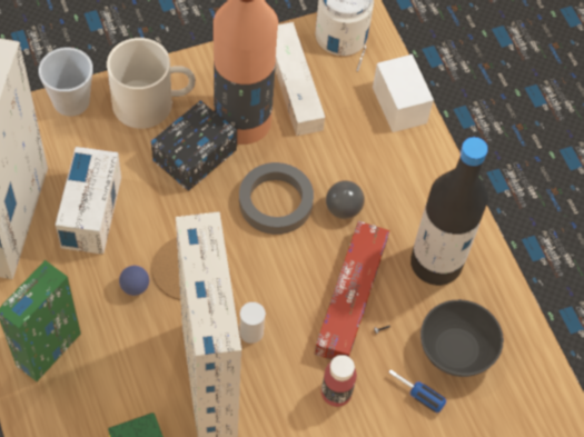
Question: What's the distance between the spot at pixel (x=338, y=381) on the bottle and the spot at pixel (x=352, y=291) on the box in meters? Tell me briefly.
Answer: Straight line: 0.16 metres.

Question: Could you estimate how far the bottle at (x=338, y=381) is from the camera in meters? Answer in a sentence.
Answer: It's roughly 1.63 metres from the lens.

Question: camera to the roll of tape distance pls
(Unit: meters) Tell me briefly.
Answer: 1.84 metres, roughly.

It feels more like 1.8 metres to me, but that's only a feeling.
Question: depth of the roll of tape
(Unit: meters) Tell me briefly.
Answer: Looks like 1.84 metres.

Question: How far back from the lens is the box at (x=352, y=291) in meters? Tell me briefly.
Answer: Approximately 1.73 metres.

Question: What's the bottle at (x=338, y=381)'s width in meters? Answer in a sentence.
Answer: That'd be about 0.04 metres.

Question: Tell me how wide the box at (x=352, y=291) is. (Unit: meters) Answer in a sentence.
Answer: I'd estimate 0.05 metres.

